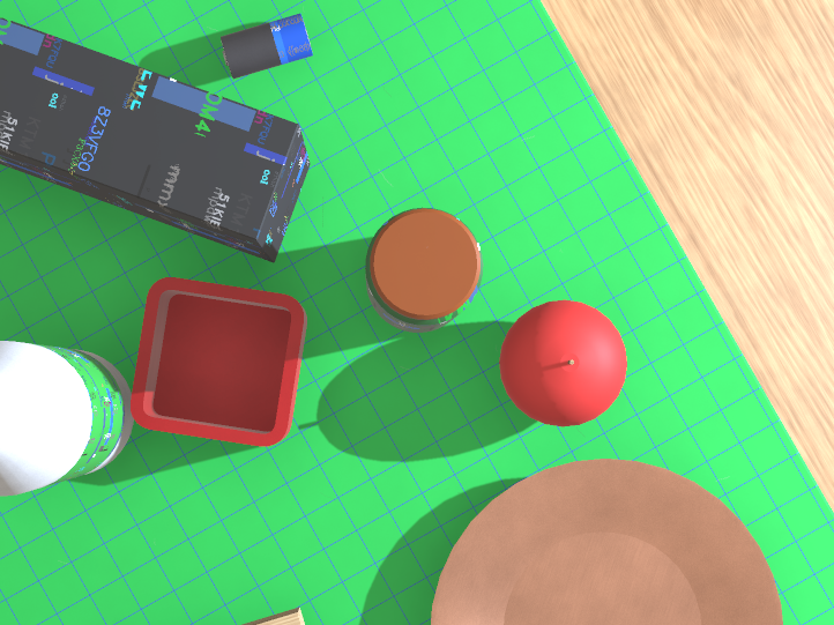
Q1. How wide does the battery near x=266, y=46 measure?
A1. 2.5 cm

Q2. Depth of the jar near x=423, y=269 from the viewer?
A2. 85.5 cm

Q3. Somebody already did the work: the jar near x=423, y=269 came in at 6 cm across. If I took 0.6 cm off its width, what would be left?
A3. 5.4 cm

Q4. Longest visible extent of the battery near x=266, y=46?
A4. 5 cm

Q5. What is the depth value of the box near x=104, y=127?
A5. 84.4 cm

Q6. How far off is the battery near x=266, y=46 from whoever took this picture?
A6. 97.1 cm

